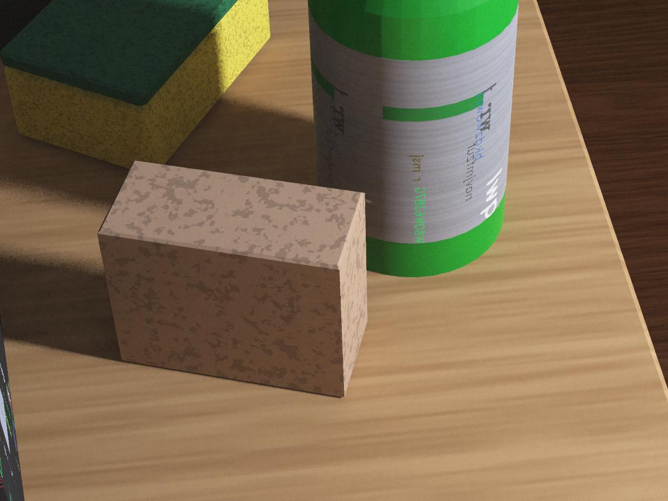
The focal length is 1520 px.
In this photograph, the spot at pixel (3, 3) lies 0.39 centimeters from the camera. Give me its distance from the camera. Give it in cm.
About 54.7 centimeters, going by the photo. Is 0.39 centimeters a typo?

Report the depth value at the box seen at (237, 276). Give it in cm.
about 41.7 centimeters

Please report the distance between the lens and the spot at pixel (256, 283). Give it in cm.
about 41.7 centimeters

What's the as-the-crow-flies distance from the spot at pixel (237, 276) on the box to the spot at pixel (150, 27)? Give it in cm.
about 13.1 centimeters

